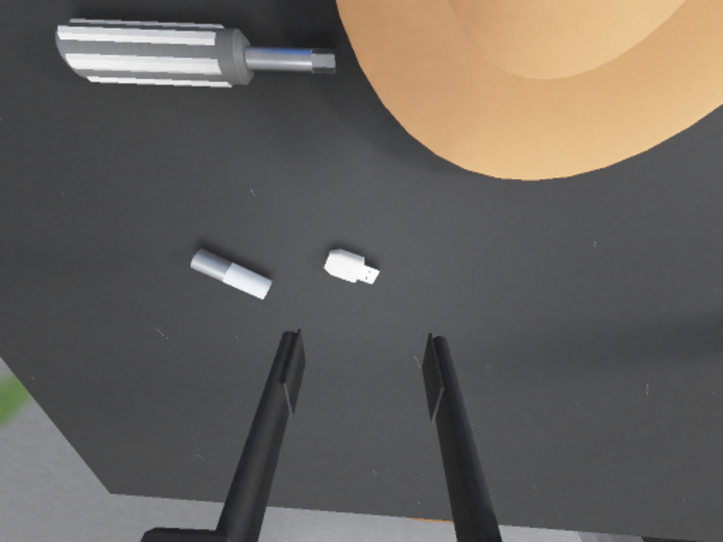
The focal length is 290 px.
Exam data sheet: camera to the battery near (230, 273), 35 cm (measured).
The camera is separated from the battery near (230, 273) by 35 cm.
